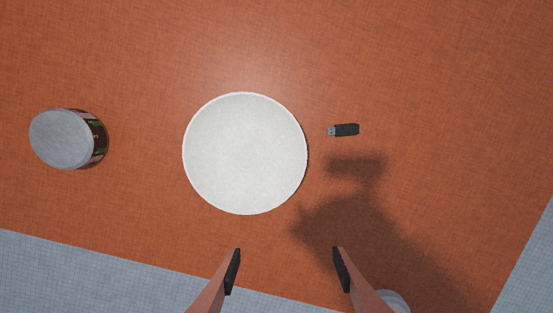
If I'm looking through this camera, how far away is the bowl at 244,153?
0.355 m from the camera.
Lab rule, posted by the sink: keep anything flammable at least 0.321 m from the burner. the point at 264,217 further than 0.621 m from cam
No.
